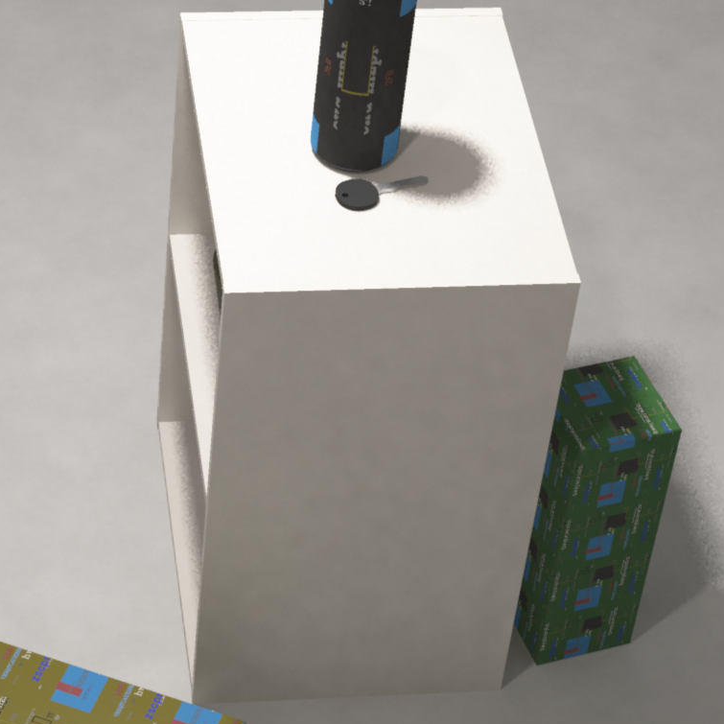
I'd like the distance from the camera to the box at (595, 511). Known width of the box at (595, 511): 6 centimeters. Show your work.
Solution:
True size = 6.0 cm (your figure)
Opposite edges: (538, 501), (658, 525)
Size in pixels = sqrt((658 - 538)**2 + (525 - 501)**2) = 122 px
Focal length ~ 2810 px
Depth = focal length * true size / size in pixels = 2810 * 6.0 / 122 = 138.2 cm
